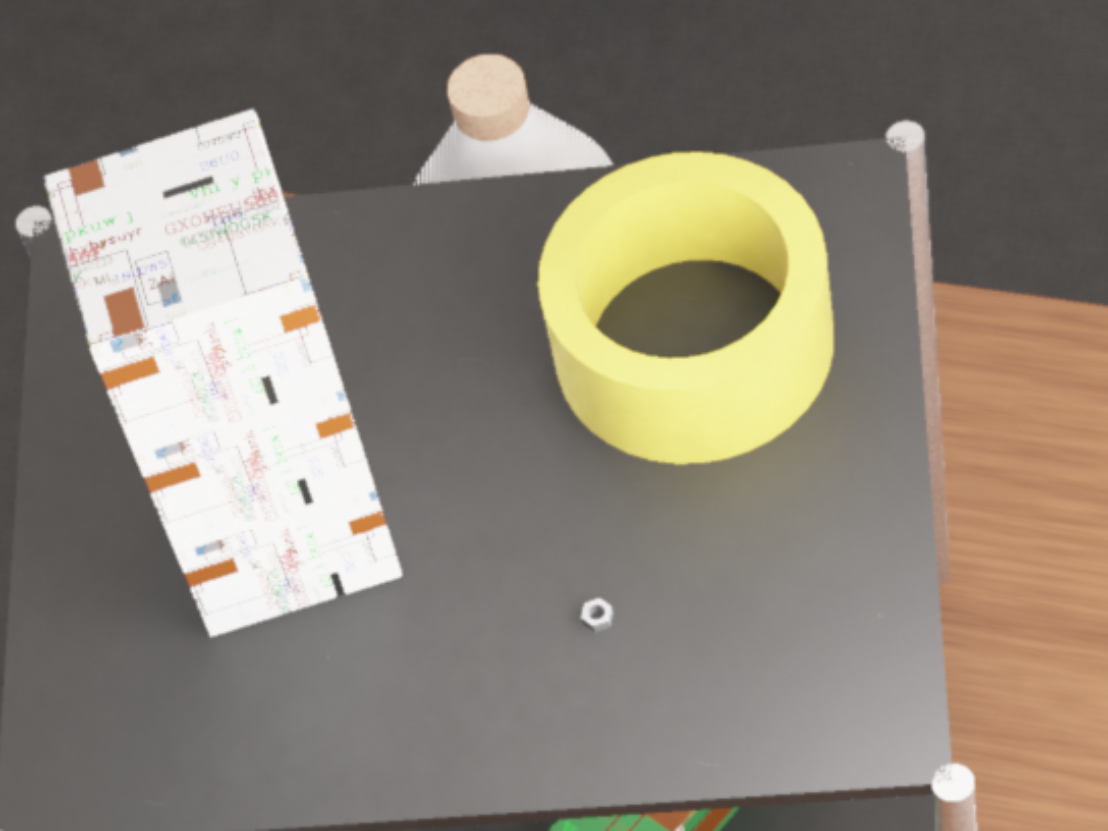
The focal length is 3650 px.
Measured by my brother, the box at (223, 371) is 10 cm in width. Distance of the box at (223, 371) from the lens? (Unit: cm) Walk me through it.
Physical size = 10.0 cm (as stated)
Edges: (116, 409), (326, 343)
Size in the image = √((326 − 116)² + (409 − 343)²) = 220 px
Depth = focal length × physical size / size in the image = 3650 × 10.0 / 220 = 165.9 cm
